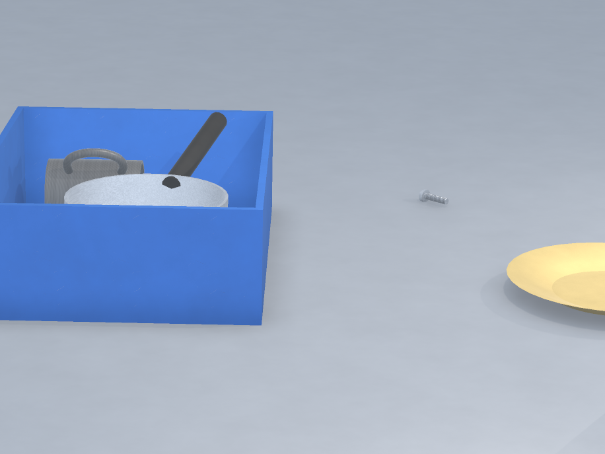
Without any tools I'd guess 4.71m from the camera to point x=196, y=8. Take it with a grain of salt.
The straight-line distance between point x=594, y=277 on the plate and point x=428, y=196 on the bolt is 0.32m.
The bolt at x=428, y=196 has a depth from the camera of 2.35m.
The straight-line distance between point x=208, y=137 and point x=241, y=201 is 0.15m.
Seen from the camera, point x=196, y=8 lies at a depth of 3.5m.
